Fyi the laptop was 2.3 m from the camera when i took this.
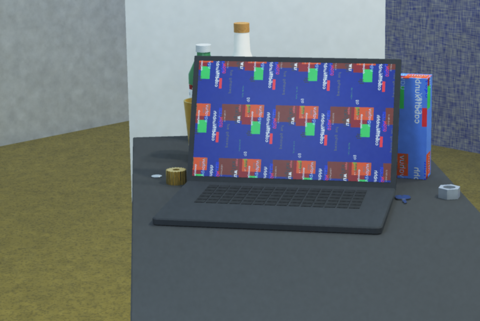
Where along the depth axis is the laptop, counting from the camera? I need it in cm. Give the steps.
Distance from the camera ~ 230.0 cm (given)
There's nothing to calculate: the depth is 230.0 cm.
